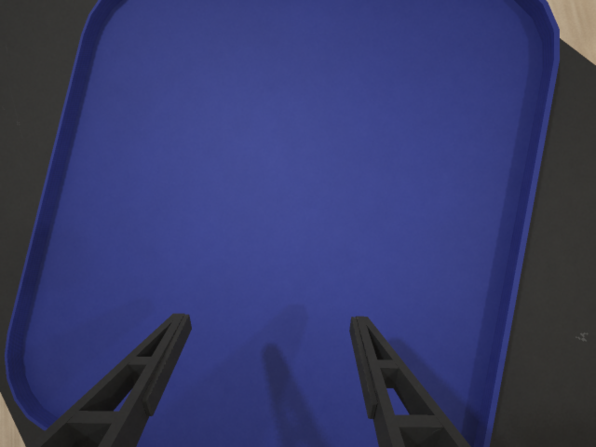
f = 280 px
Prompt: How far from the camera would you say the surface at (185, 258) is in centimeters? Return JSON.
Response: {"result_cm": 18}

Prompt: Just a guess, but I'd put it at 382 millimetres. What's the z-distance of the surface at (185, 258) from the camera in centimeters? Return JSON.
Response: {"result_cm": 18}

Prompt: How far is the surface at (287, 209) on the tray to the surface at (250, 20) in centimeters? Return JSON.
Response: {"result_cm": 12.8}

